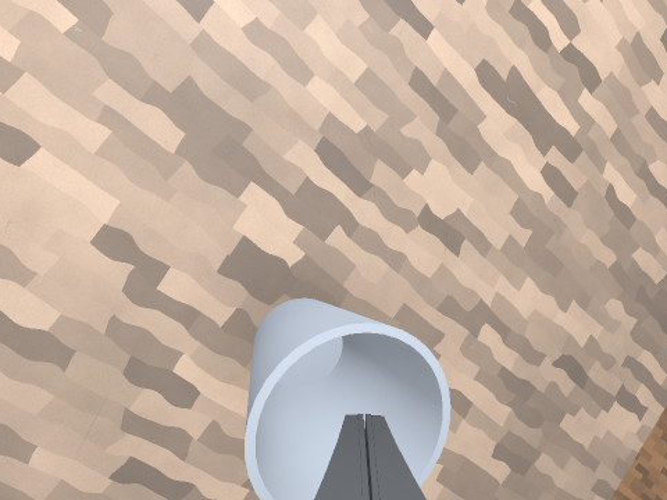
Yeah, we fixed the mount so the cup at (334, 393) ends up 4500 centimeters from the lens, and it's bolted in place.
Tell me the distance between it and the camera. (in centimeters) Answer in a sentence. It looks closer to 17.8 centimeters, so I'd double-check that 4500 centimeters.
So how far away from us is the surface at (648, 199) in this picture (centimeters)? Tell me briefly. Around 25.2 centimeters.
